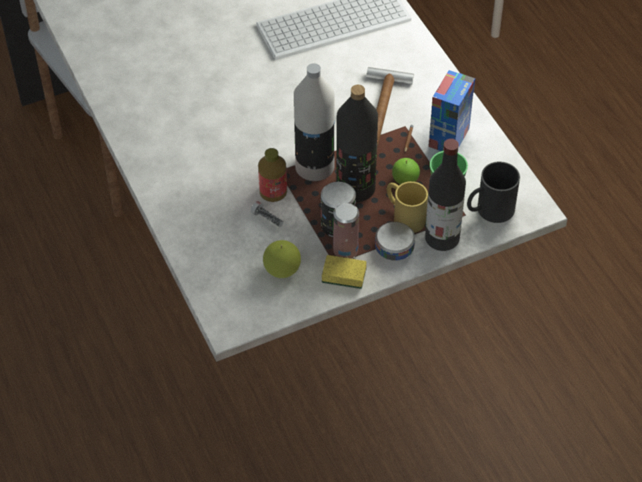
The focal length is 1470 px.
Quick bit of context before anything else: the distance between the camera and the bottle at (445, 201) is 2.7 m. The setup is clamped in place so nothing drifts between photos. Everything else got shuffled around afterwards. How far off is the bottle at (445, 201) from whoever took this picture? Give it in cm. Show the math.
Distance = 270.0 cm (from the question)
There's nothing to calculate: the depth is 270.0 cm.
